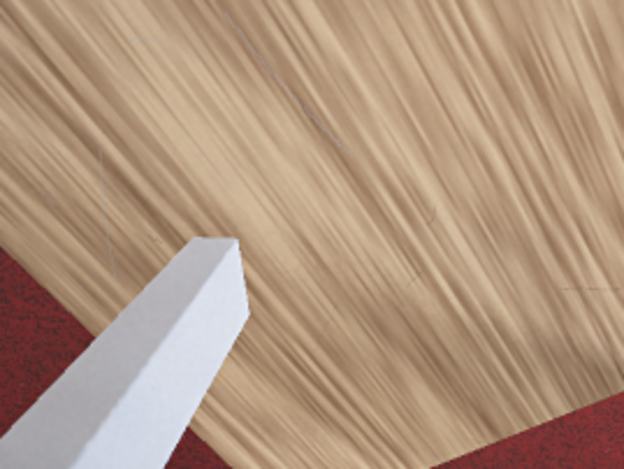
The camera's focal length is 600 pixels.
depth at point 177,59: 201 mm
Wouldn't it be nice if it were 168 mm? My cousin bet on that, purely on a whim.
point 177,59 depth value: 201 mm
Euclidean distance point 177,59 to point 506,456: 1591 mm
